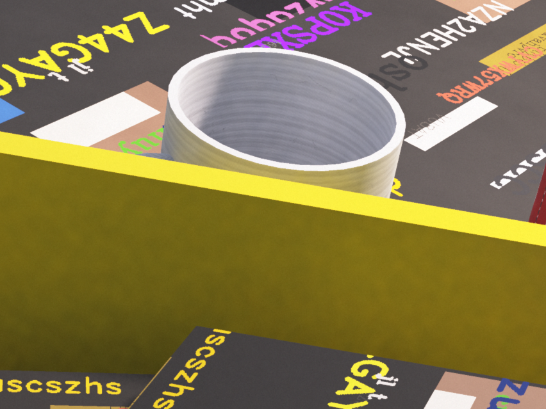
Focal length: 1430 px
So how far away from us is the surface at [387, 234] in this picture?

396 mm

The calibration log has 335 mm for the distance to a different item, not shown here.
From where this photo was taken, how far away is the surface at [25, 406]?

372 mm

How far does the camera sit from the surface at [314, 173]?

440 mm

